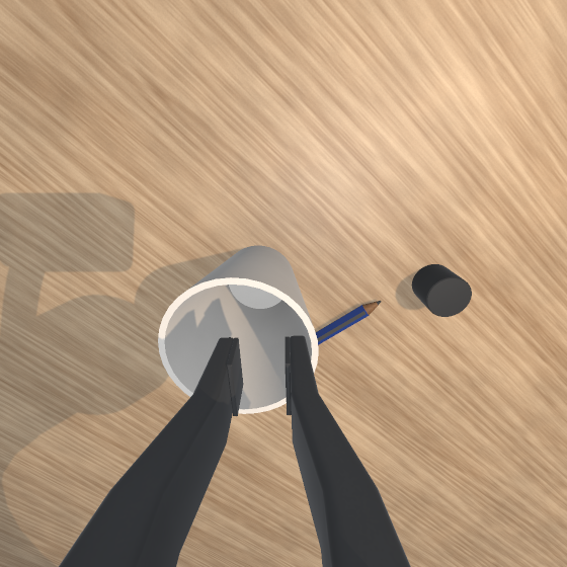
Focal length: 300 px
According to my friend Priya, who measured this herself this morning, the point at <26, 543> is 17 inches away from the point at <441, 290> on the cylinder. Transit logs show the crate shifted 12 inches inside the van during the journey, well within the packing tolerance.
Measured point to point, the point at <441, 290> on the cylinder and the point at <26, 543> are 17 inches apart.
